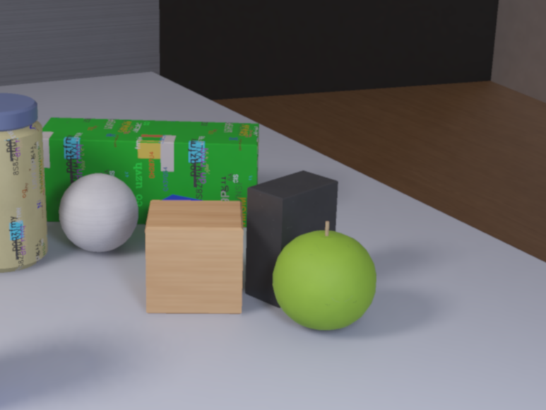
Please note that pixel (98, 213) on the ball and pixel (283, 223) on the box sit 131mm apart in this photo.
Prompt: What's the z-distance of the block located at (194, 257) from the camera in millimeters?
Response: approx. 599mm

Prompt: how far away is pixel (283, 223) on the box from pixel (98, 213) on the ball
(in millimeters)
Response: 131mm

